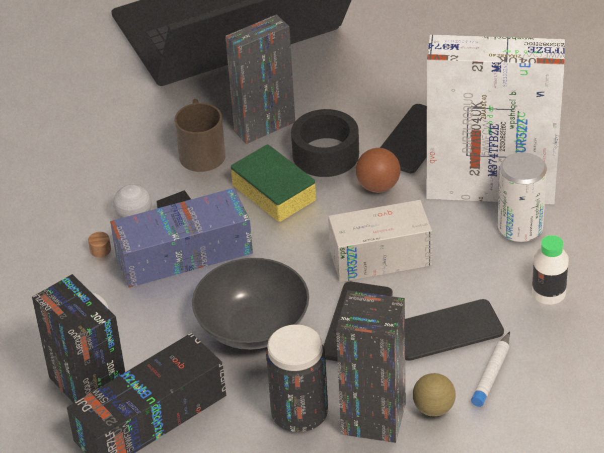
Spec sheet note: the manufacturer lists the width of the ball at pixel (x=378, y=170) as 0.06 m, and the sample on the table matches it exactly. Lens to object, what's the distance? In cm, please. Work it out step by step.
True size = 6.0 cm (from the question)
Edges: (356, 170), (399, 170)
Apparent size = 399 − 356 = 43 px
Focal length ≈ 1800 px
Distance from the camera = focal length × true size / apparent size = 1800 × 6.0 / 43 = 251.2 cm
